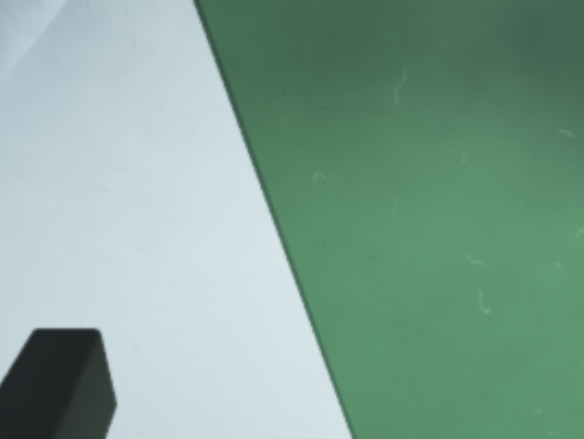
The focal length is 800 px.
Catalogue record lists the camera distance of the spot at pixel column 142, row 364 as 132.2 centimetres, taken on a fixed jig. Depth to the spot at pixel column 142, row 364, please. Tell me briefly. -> It's 132.2 centimetres away.
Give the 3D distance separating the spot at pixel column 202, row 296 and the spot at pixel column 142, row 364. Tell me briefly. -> It comes to 17.1 centimetres.
